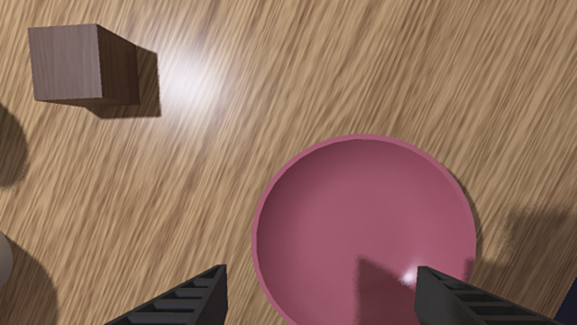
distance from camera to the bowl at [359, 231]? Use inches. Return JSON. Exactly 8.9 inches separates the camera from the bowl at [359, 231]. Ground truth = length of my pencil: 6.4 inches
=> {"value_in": 8.9}
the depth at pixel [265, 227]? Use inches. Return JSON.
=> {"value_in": 8.3}
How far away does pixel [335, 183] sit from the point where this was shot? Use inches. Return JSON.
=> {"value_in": 8.8}
